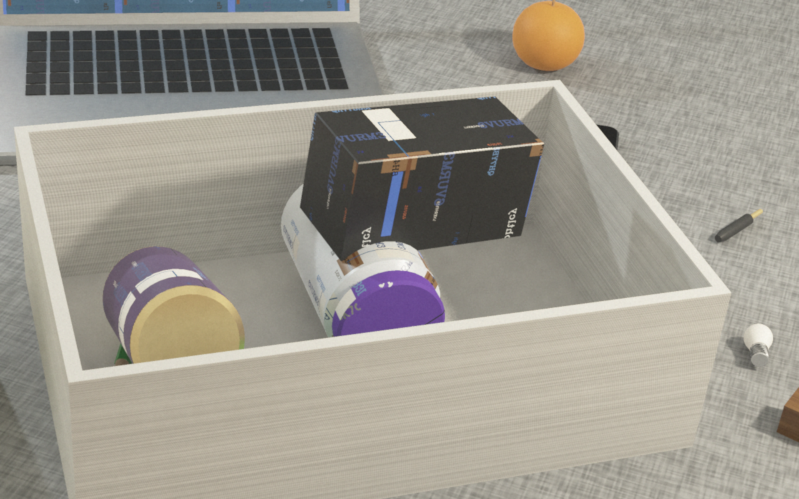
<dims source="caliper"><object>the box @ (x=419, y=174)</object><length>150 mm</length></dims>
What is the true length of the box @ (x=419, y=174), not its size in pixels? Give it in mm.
150 mm

